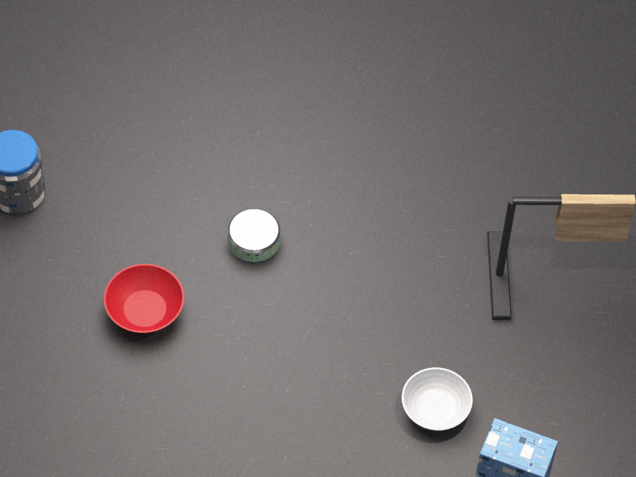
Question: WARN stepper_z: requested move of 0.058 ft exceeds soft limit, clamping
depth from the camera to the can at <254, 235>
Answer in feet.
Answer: 11.4 ft.

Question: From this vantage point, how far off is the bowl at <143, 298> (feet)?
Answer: 11.3 ft.

